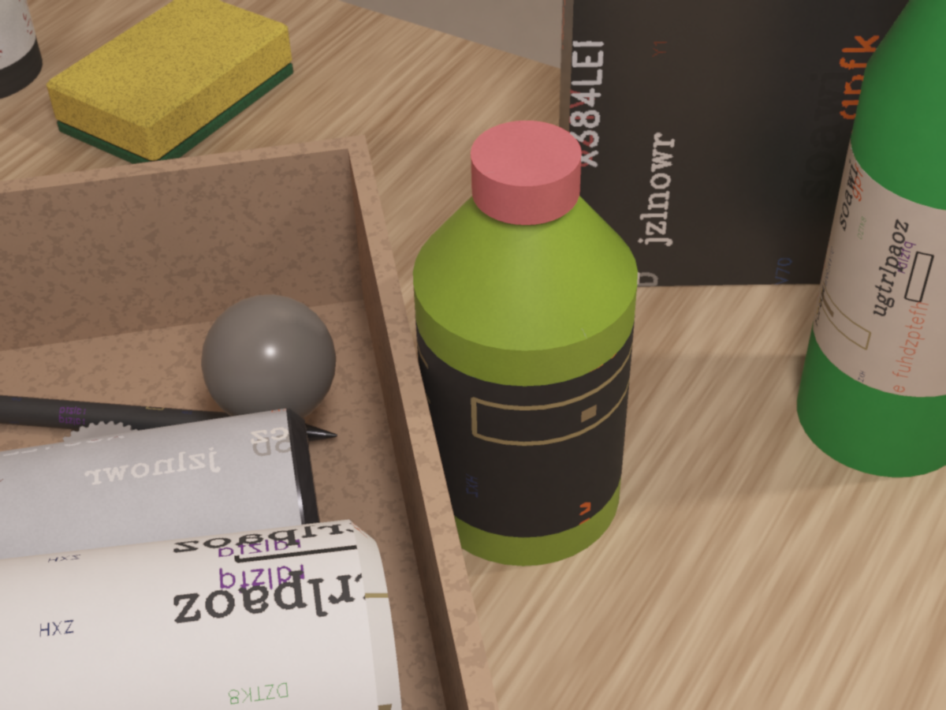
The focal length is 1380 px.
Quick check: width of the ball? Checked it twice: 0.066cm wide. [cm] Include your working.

0.066cm can't be right, so I'll go by the picture.
Depth: about 43.4 cm
Opposite edges: (202, 354), (335, 357)
Size in pixels = sqrt((335 - 202)^2 + (357 - 354)^2) = 133 px
Physical size = depth * size in pixels / focal length = 43.4 * 133 / 1380 = 4.2 cm
